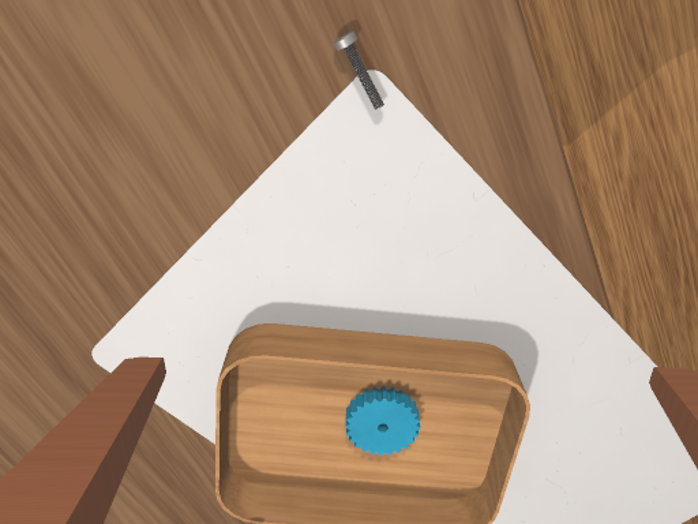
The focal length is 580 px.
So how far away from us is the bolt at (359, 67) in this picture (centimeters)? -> 29.3
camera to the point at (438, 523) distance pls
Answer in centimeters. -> 41.8
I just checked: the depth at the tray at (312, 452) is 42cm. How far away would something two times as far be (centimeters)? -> 84
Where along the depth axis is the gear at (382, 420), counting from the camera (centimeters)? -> 39
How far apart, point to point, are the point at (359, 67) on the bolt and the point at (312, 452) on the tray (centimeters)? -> 26.9
